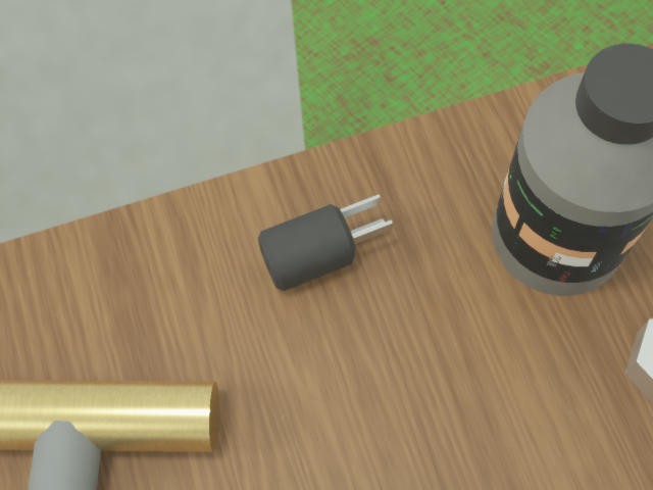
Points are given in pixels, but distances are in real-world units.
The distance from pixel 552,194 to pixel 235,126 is 58.6 centimeters.
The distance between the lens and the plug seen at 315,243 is 36.6 centimeters.
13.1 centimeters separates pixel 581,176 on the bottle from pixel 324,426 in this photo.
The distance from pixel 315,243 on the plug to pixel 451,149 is 8.2 centimeters.
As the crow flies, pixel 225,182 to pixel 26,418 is 12.4 centimeters.
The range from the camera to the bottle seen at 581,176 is 28.8 centimeters.
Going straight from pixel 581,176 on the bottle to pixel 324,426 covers 13.1 centimeters.
